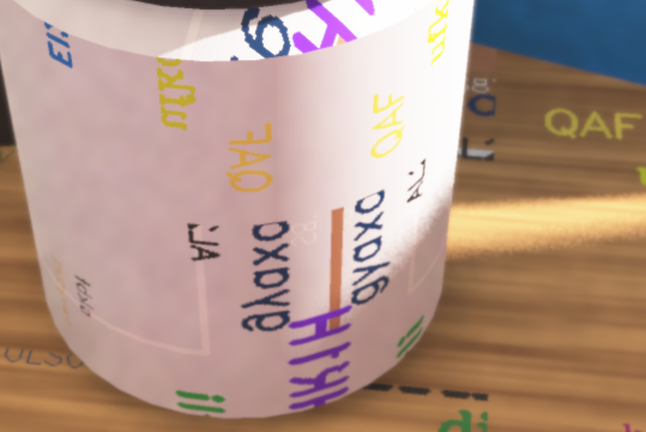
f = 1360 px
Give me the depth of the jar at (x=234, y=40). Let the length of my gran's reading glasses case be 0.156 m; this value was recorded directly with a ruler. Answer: 0.192 m.
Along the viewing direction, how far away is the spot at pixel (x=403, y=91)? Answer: 0.21 m.
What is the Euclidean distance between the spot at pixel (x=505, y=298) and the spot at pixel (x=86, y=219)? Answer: 0.096 m.
